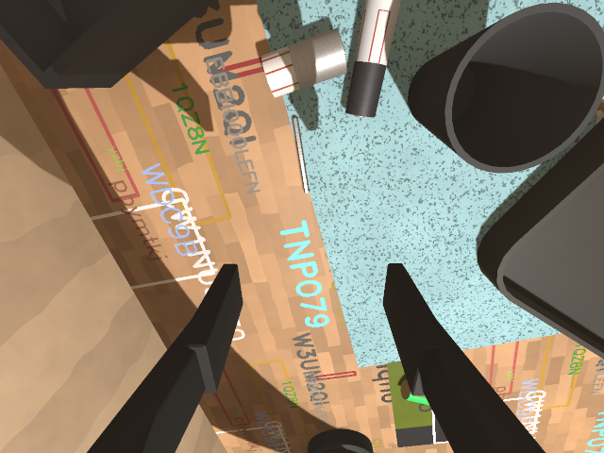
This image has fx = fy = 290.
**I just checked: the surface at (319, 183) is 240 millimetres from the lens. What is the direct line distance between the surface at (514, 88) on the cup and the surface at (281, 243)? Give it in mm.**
197 millimetres

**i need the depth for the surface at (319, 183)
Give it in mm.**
240 millimetres

